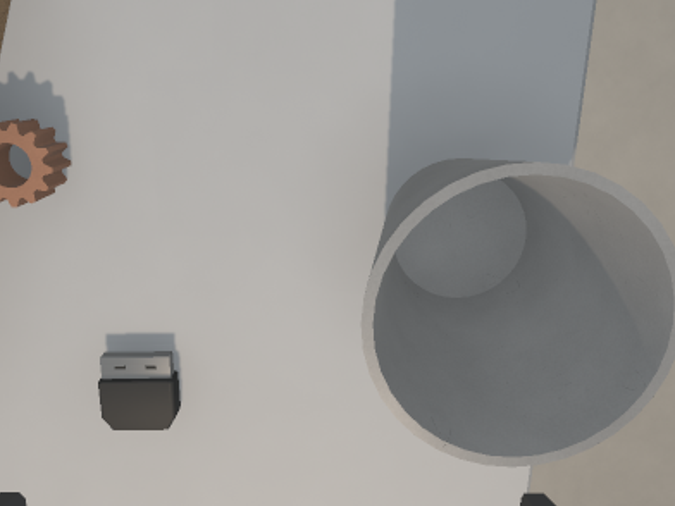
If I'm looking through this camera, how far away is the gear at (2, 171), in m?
0.238 m

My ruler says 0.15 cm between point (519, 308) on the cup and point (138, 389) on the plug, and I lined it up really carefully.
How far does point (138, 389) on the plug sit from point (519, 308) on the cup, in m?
I think there's been a mix-up: it looks like 0.149 m, not 0.15 cm.

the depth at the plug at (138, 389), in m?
0.259 m

